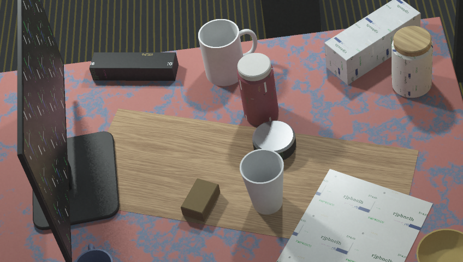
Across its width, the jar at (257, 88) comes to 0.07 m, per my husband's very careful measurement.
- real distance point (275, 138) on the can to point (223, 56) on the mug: 0.22 m.
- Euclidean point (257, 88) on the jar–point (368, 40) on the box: 0.28 m.
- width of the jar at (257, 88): 0.07 m.
